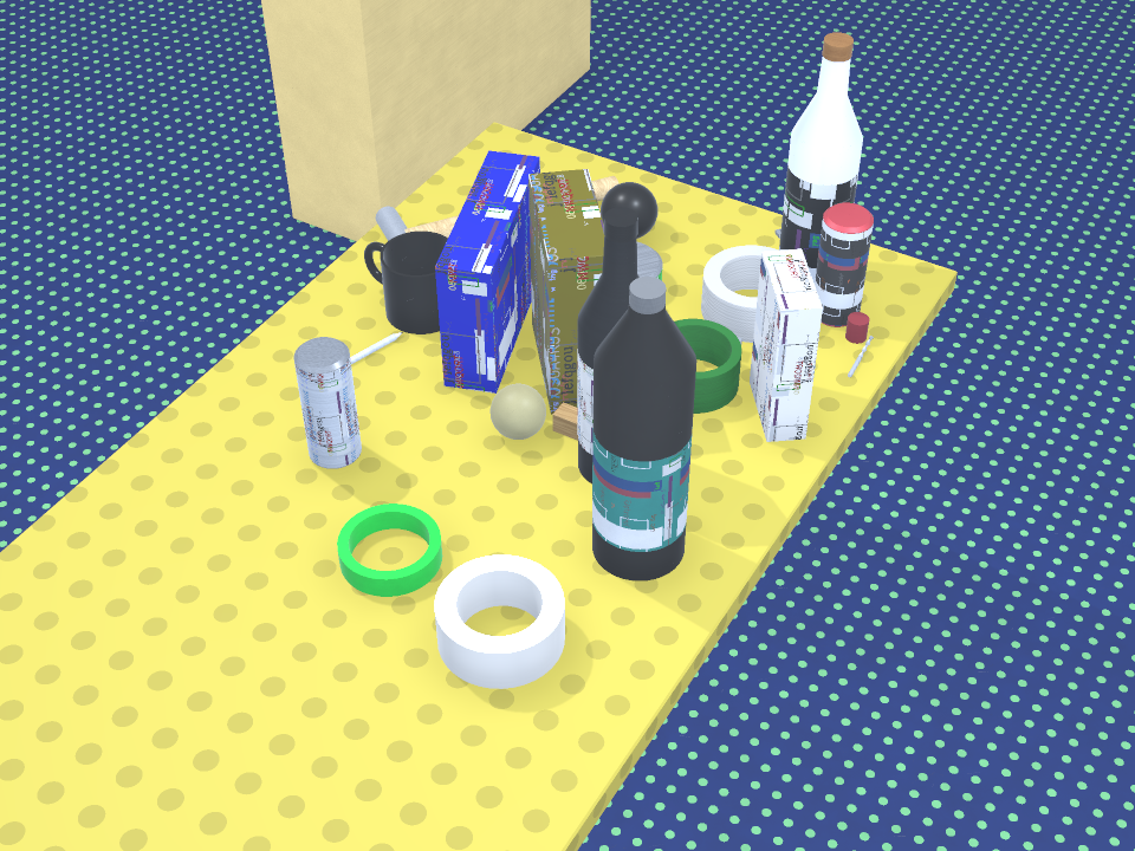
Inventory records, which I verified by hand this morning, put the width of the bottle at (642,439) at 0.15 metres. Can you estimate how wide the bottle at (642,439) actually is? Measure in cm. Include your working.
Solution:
Physical span = 15.0 cm (from the question)
So the width is 15.0 cm.
